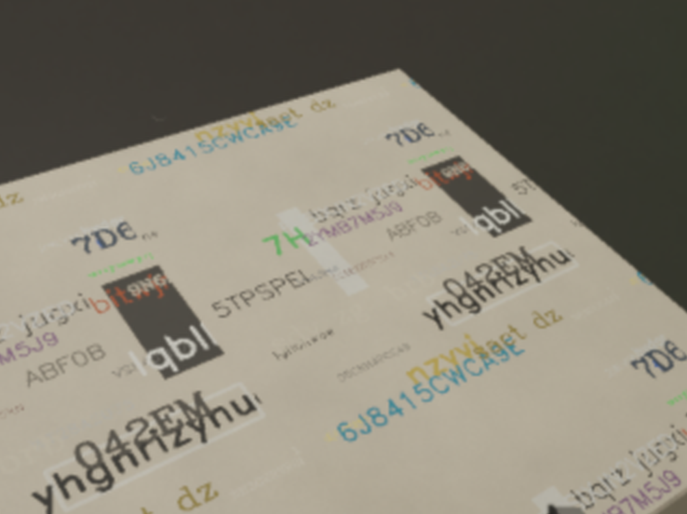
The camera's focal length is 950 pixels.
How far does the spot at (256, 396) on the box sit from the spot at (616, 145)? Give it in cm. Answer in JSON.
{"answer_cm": 24.6}

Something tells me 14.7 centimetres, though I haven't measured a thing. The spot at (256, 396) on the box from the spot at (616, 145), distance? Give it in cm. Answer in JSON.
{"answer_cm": 24.6}

